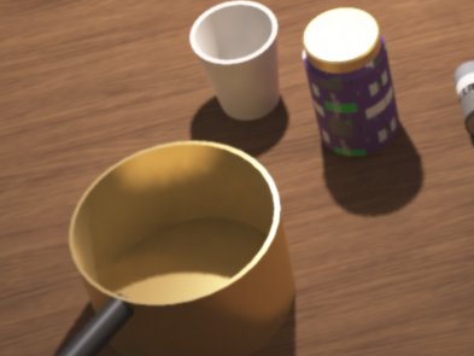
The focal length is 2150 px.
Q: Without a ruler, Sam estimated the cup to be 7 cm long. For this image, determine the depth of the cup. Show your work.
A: True span ≈ 10.2 cm
Opposite edges: (232, 3), (237, 118)
Span in pixels = sqrt((237 - 232)^2 + (118 - 3)^2) = 115 px
Distance = focal length * true span / span in pixels = 2150 * 10.2 / 115 = 190.7 cm
